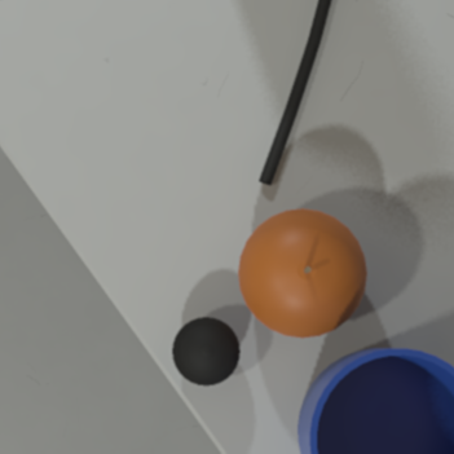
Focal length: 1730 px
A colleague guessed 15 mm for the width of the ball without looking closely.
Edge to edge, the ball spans 31 mm.
